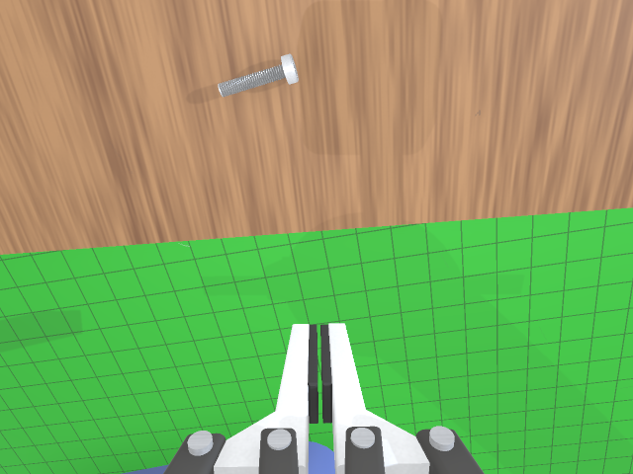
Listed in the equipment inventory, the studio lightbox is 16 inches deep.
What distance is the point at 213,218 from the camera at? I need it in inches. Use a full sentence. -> The camera sees the point at 213,218 at a depth of 6.7 inches.
